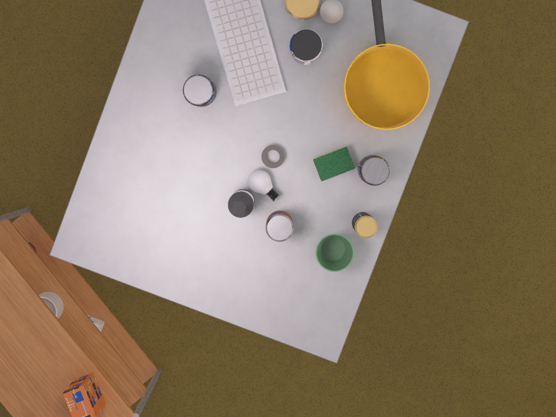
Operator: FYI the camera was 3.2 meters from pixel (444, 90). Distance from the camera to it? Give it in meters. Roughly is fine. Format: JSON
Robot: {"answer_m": 3.2}
